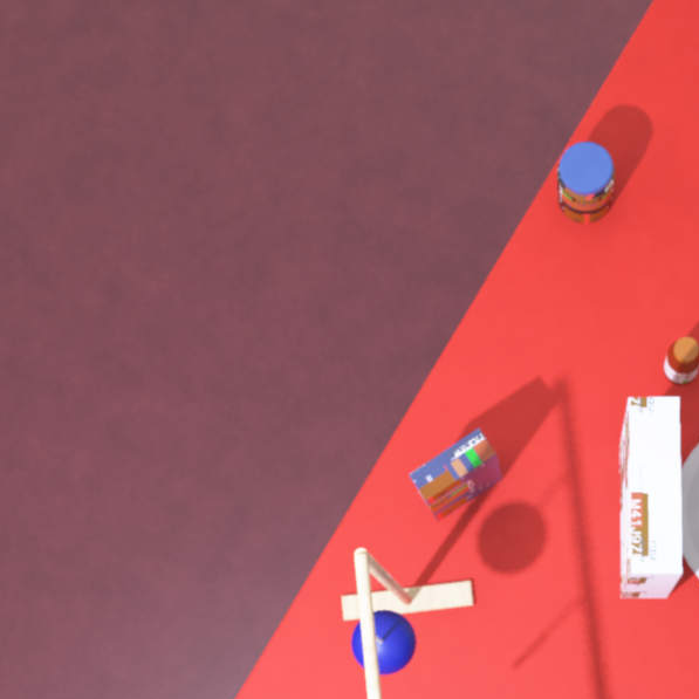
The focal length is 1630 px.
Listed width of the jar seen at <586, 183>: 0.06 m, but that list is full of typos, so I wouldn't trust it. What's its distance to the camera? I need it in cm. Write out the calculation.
True size ≈ 6.9 cm
Edges: (557, 182), (614, 182)
Apparent size = 614 - 557 = 57 px
Distance from the camera = focal length × true size / apparent size = 1630 × 6.9 / 57 = 197.3 cm
